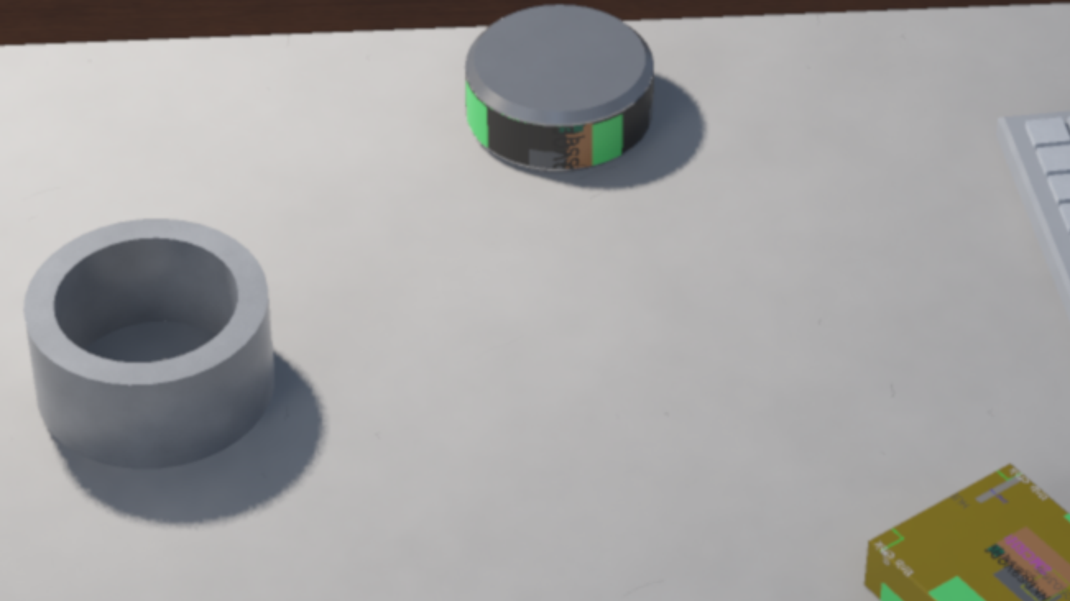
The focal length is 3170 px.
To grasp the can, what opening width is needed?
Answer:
83 mm
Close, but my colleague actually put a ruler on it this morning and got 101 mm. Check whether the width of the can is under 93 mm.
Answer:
no
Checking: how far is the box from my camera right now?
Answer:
1437 mm
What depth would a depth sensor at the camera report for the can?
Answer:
1710 mm
